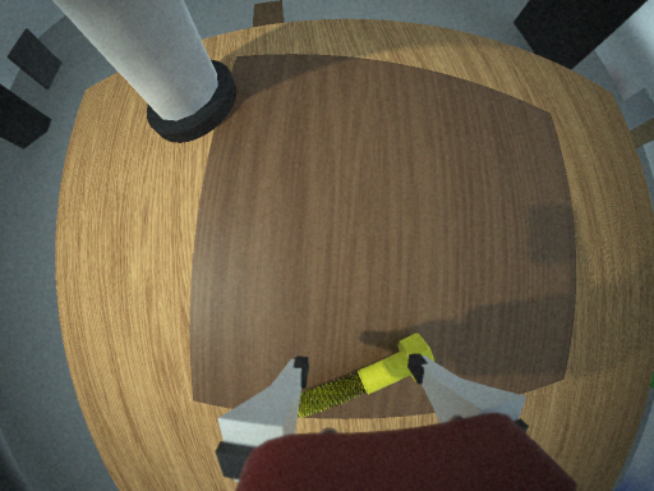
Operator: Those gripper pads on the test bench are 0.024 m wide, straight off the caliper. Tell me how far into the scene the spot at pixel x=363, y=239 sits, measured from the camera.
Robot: Roughly 0.195 m.
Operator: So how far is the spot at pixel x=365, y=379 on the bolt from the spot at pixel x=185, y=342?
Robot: Roughly 0.143 m.
